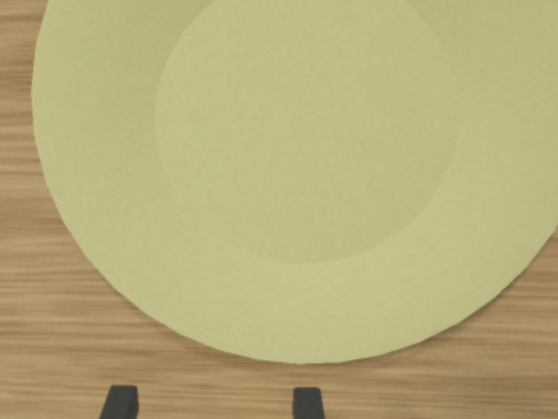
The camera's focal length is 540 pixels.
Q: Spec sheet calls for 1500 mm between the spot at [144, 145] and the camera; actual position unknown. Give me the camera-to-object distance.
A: 245 mm
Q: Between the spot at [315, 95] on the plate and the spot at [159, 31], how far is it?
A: 72 mm
